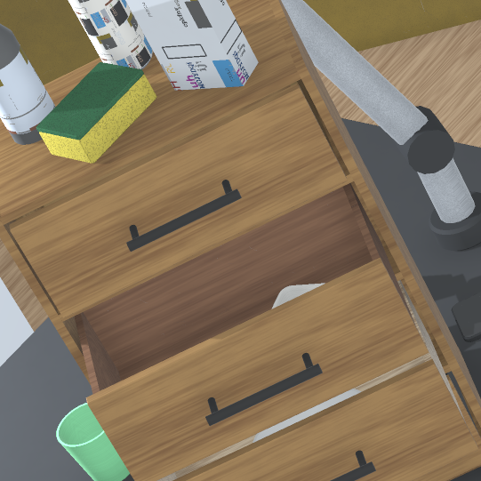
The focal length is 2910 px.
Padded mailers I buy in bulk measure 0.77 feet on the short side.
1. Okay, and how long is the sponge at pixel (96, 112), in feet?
roughly 0.4 feet
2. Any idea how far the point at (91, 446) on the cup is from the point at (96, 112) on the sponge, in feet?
roughly 2.1 feet
